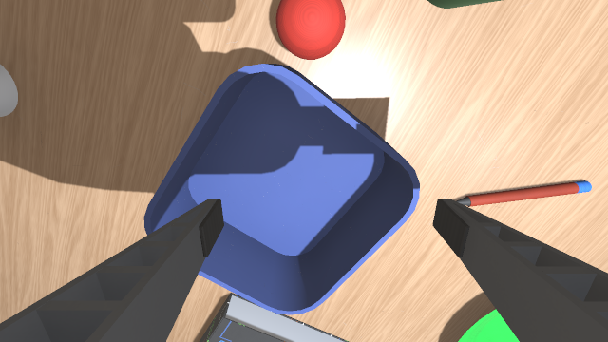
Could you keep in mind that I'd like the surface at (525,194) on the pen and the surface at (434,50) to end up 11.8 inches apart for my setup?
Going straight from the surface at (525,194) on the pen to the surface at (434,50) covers 5.7 inches.
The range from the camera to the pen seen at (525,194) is 8.9 inches.
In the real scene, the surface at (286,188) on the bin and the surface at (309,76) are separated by 3.6 inches, point to point.
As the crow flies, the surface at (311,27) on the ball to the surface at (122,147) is 7 inches.
